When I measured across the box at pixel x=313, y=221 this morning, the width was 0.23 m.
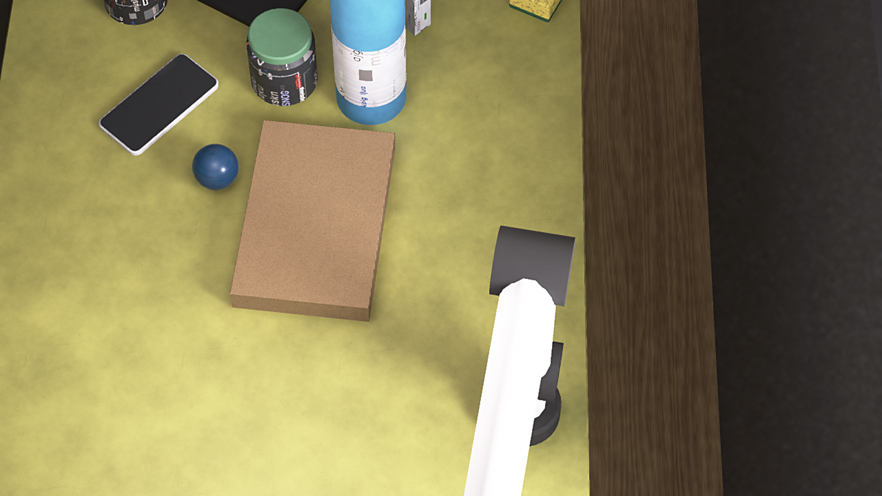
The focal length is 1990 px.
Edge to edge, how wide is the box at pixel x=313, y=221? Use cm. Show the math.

True size = 23.0 cm (from the question)
No estimate is needed, so the answer is 23.0 cm.
